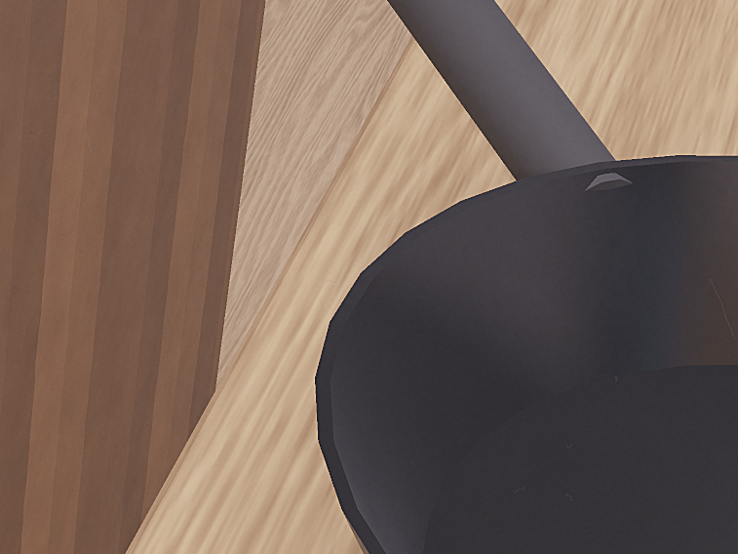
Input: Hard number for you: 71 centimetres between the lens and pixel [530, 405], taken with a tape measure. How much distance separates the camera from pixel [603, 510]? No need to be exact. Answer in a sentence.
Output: The camera sees pixel [603, 510] at a depth of 67 centimetres.
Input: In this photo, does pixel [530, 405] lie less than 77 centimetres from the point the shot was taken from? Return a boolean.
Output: true
